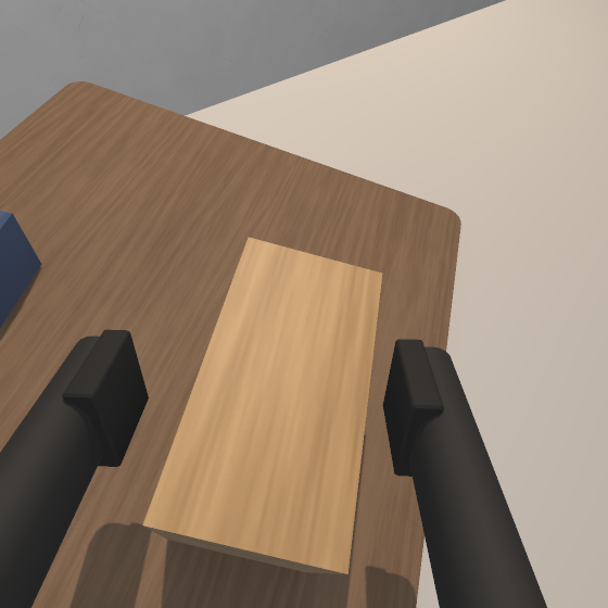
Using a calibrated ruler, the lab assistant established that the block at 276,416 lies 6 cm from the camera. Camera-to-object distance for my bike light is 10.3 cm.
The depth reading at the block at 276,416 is 6 cm.
